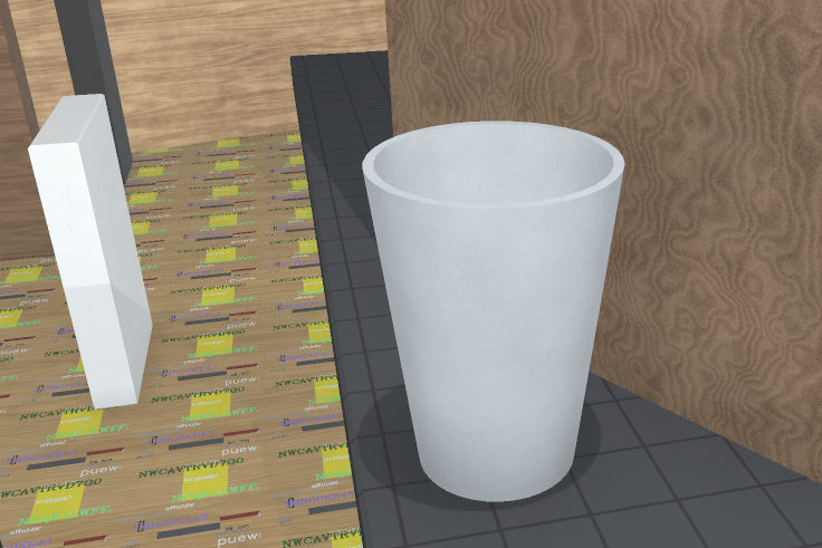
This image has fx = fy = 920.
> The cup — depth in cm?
24.3cm
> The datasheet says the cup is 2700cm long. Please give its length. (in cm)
That 2700cm doesn't fit this picture. I'd estimate 11.6cm.
